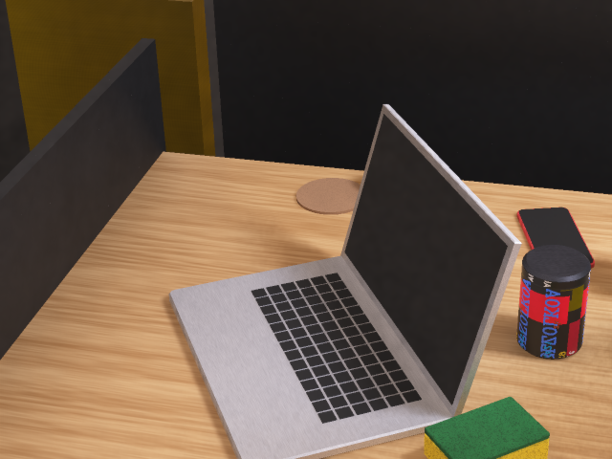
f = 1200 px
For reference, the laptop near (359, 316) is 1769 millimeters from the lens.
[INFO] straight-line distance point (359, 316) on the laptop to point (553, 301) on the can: 292 millimeters
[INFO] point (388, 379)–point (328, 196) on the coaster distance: 541 millimeters
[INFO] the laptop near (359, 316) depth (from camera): 1769 millimeters
